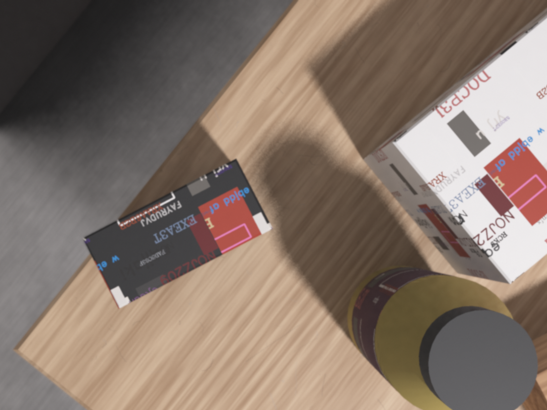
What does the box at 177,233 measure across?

I'd estimate 1.1 inches.

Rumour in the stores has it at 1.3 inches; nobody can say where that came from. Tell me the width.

1.1 inches, roughly.

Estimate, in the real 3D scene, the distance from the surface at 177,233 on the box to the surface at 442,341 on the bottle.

Close to 4.2 inches.

